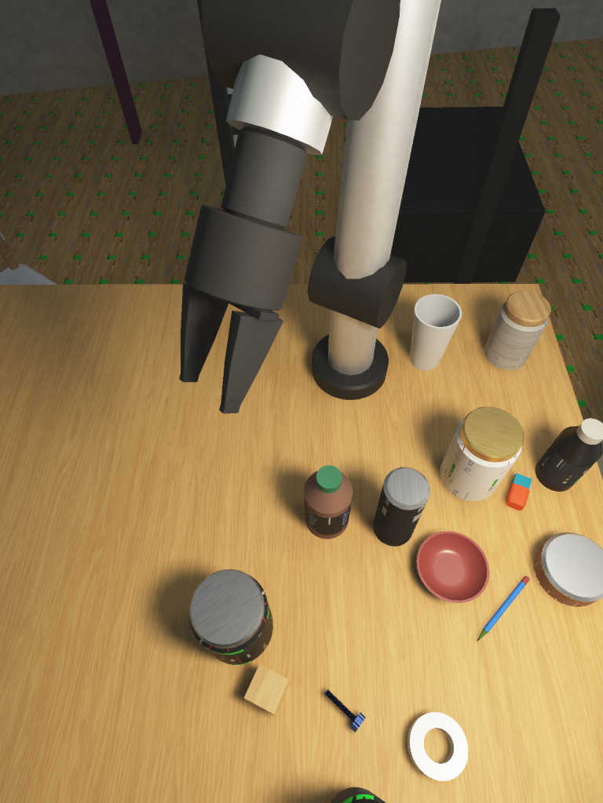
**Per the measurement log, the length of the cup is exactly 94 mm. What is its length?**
94 mm

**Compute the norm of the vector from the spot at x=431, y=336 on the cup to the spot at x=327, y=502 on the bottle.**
242 mm

